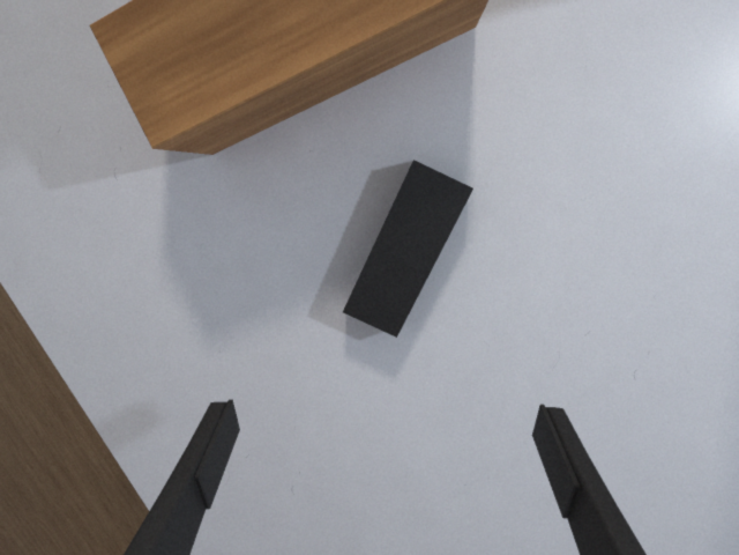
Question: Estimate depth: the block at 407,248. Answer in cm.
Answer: 26.7 cm

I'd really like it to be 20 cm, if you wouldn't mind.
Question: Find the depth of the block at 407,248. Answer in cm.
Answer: 26.7 cm

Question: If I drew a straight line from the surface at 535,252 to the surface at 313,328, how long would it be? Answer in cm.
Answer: 16.6 cm

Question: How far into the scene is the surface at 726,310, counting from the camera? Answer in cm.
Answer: 28 cm

